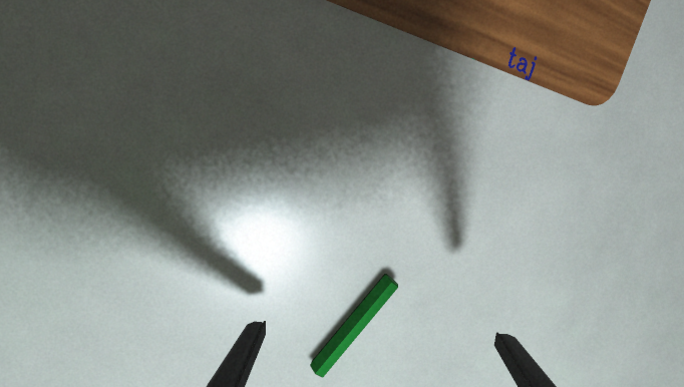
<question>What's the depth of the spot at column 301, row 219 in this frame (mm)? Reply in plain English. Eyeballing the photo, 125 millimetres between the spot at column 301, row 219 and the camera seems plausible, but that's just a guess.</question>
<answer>The distance from the camera to the spot at column 301, row 219 is 113 millimetres.</answer>
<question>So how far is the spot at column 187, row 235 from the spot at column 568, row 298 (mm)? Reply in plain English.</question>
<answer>The segment joining the spot at column 187, row 235 and the spot at column 568, row 298 has a length of 179 millimetres.</answer>
